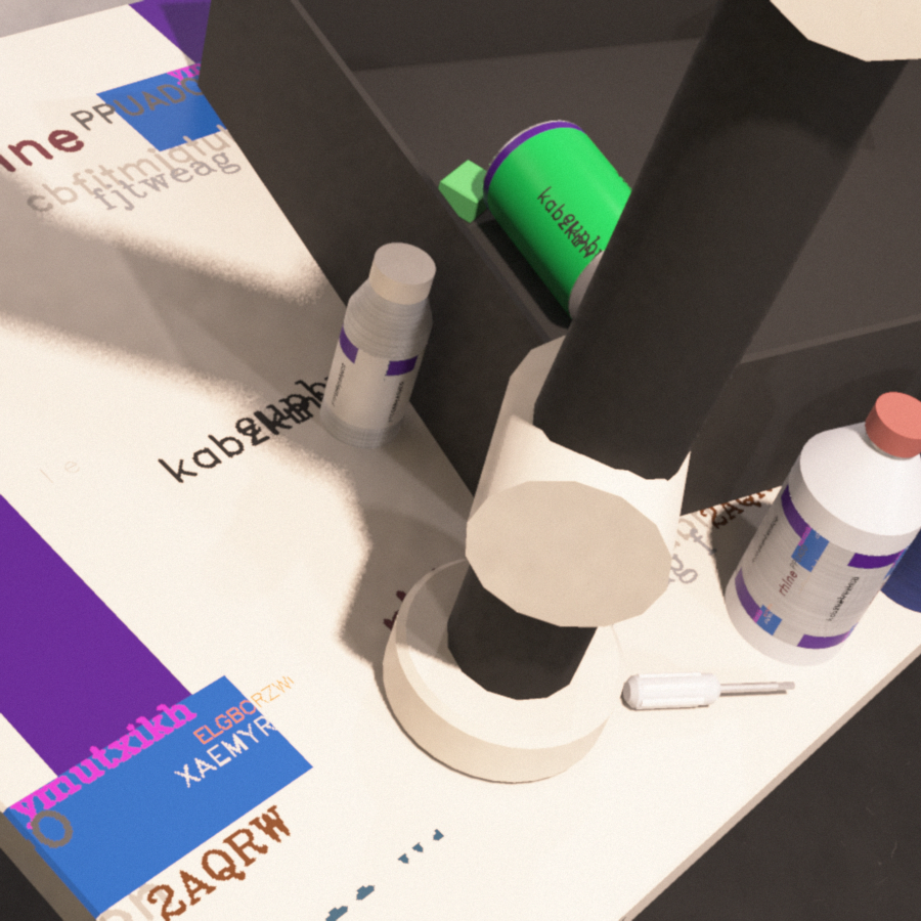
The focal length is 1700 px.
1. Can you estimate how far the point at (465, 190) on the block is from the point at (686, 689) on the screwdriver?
36.4 cm
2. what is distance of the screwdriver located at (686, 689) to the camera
82 cm
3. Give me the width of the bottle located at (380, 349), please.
4.2 cm
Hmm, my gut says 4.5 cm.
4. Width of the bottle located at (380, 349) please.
4.2 cm
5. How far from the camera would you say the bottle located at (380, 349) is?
83.4 cm
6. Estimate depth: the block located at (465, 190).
102.6 cm
